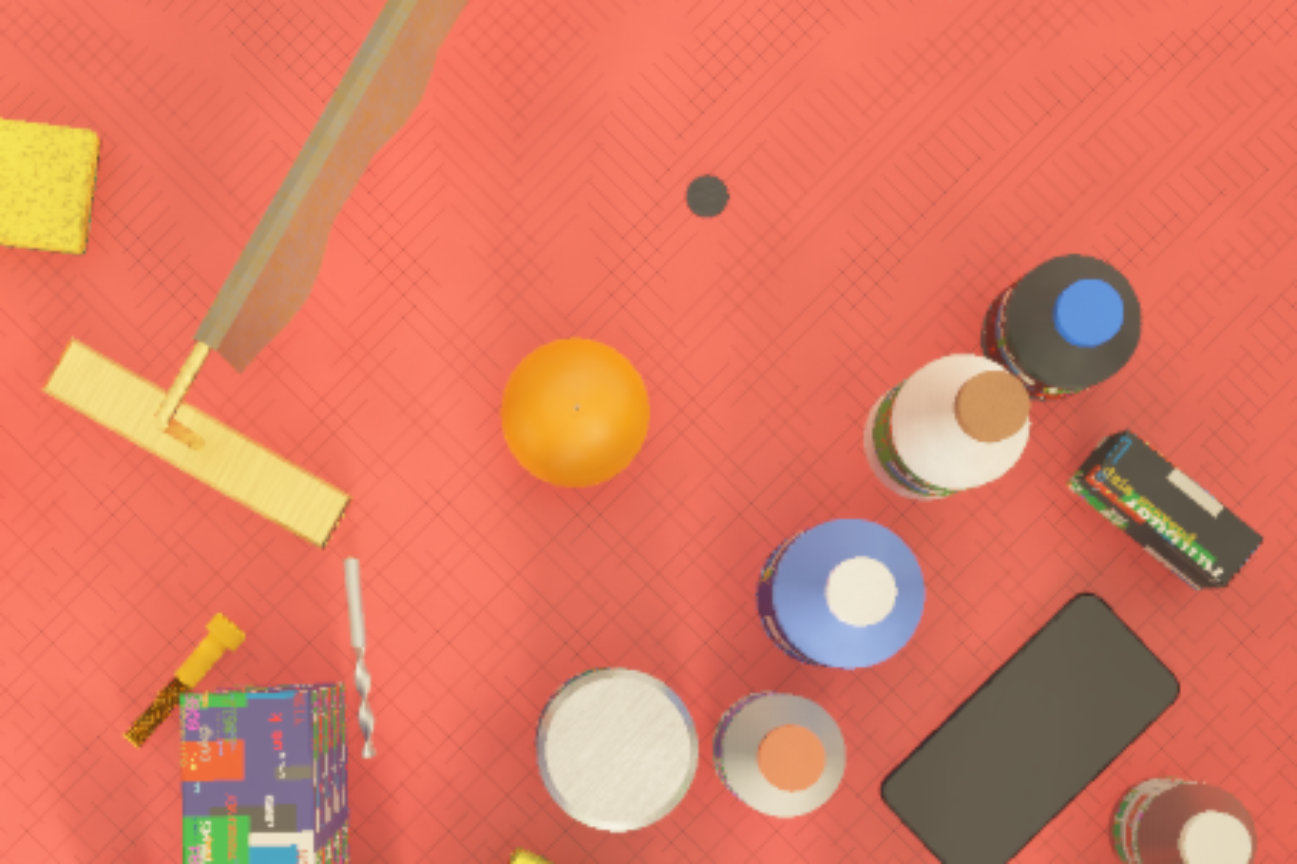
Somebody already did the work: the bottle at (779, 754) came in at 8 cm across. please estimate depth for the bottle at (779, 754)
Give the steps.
Real span = 8.0 cm (from the question)
Edges: (714, 754), (845, 754)
Span in the image = 845 - 714 = 131 px
Focal length ~ 3220 px
Depth = focal length * real span / span in the image = 3220 * 8.0 / 131 = 196.6 cm
